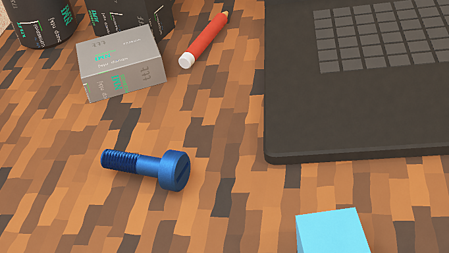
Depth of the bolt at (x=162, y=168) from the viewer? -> 400 mm
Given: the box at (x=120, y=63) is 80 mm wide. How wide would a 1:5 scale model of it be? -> 16 mm
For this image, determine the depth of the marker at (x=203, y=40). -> 576 mm
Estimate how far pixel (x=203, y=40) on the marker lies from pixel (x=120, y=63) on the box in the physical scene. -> 97 mm
